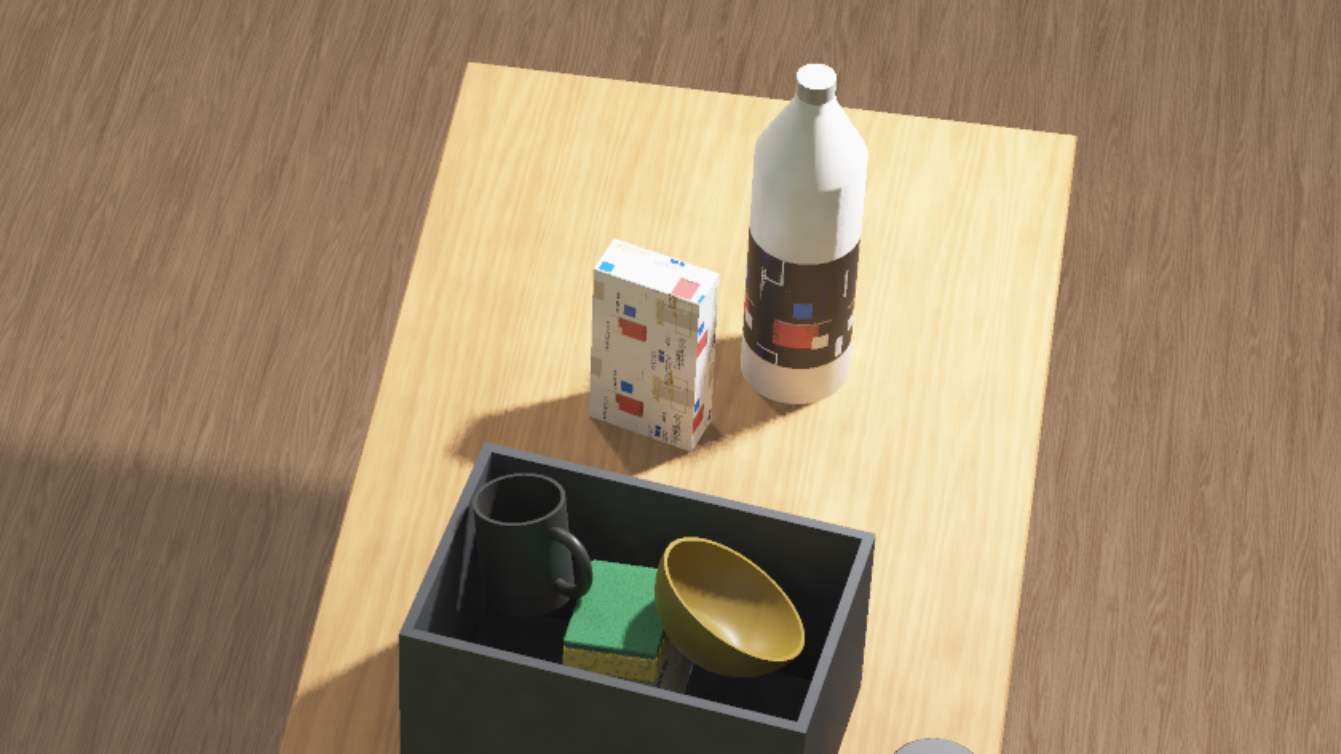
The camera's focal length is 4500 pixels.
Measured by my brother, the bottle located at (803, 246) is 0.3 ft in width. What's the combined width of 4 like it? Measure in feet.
1.2 ft
